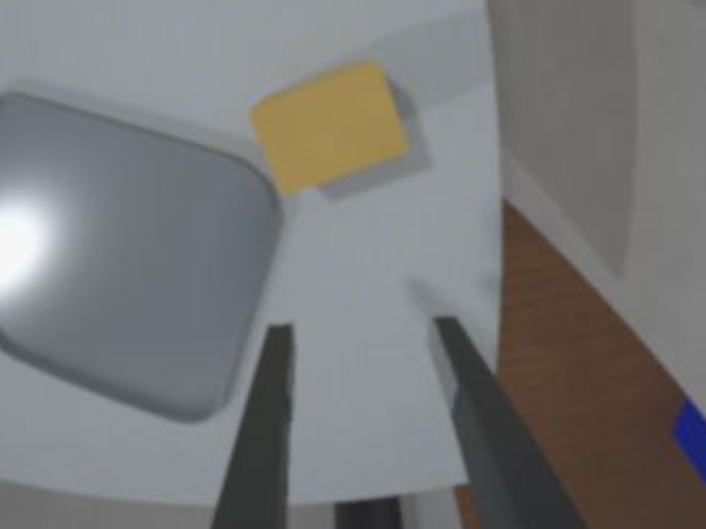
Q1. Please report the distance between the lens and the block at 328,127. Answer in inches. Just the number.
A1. 6.6

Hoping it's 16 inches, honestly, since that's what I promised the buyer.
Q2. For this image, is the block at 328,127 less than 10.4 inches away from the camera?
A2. yep

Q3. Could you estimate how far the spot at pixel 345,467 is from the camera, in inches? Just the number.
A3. 13.6

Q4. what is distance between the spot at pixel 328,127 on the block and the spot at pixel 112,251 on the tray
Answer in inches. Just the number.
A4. 6.3

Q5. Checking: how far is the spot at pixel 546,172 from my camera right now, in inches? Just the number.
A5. 28.1

